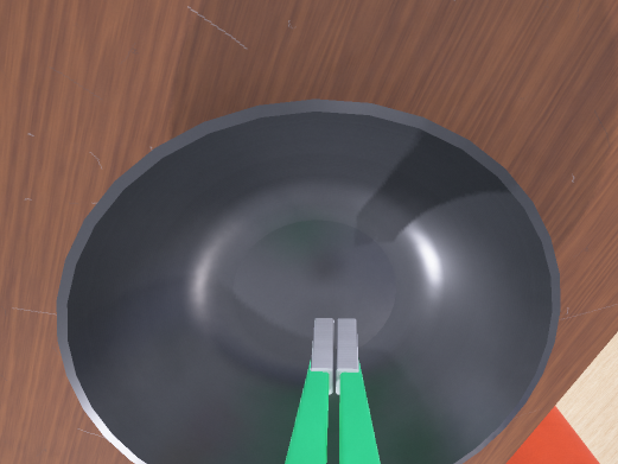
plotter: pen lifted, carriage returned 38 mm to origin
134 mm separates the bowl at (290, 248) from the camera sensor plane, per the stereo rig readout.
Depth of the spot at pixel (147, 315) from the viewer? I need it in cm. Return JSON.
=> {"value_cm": 12.6}
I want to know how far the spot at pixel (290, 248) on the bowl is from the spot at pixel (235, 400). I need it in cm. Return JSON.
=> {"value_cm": 6.2}
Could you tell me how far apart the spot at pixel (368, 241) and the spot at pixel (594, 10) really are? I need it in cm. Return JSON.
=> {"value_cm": 9.4}
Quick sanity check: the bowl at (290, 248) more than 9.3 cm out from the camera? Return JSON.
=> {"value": true}
